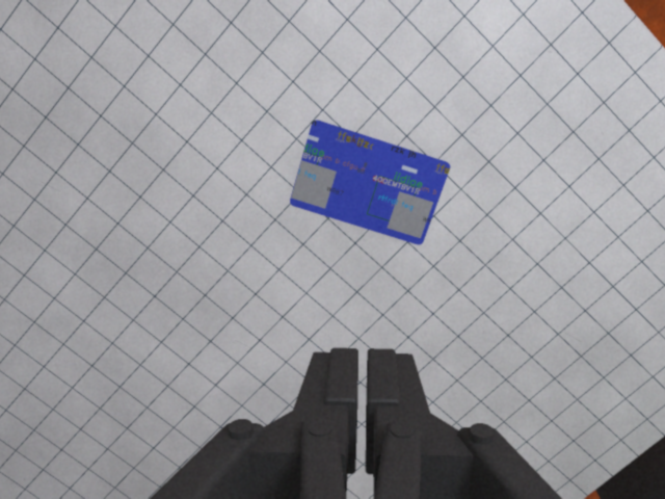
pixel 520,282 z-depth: 0.37 metres.
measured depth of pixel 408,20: 0.33 metres.
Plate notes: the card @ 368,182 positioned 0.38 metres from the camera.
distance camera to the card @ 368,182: 0.38 metres.
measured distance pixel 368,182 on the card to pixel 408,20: 0.1 metres.
